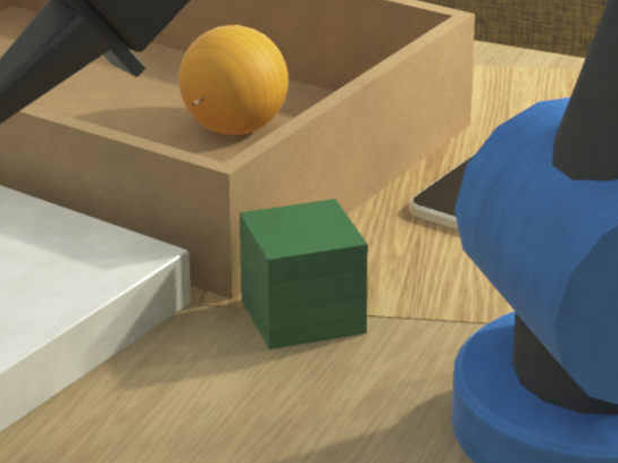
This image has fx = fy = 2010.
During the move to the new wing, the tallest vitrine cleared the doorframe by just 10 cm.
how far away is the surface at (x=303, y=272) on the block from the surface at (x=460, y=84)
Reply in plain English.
I'd say 26.8 cm.
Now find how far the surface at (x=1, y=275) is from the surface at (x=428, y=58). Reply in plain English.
They're about 30.7 cm apart.
